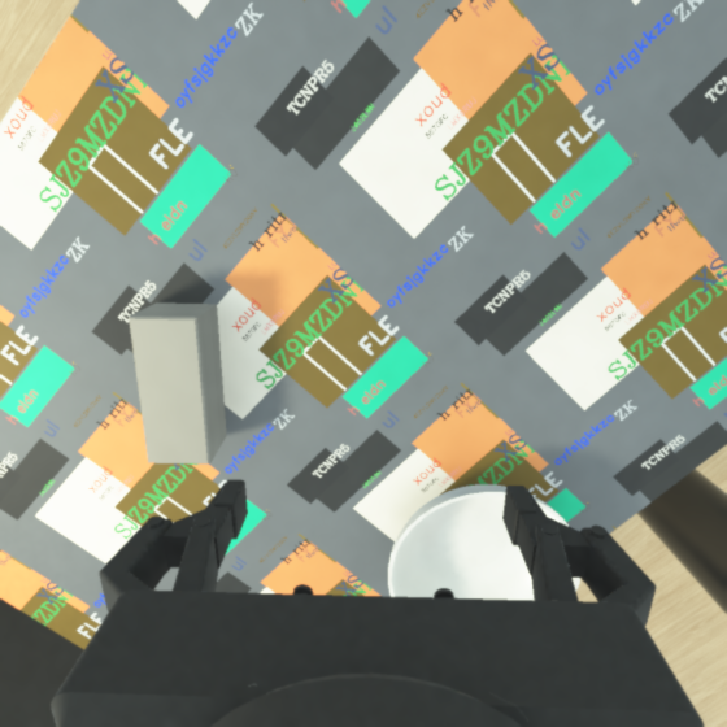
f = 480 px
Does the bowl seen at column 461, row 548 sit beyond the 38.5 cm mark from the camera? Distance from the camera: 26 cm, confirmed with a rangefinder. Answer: No
